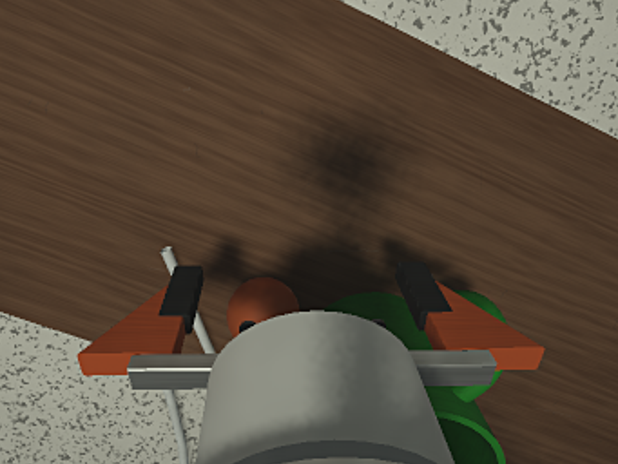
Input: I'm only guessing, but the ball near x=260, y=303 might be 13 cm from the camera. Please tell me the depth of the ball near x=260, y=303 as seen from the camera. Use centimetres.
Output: 20.7
